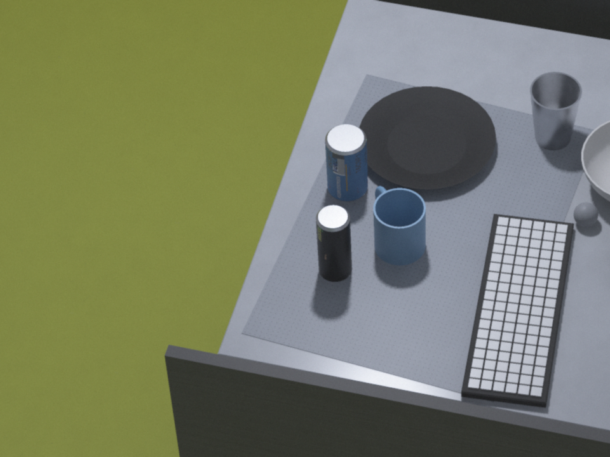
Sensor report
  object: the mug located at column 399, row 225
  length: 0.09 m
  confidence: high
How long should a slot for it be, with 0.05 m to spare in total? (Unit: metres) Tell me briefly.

That would be 0.14 m.

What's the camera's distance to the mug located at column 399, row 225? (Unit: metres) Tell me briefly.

2.75 m.

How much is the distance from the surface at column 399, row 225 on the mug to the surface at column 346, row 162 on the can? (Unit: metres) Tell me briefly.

Straight line: 0.1 m.

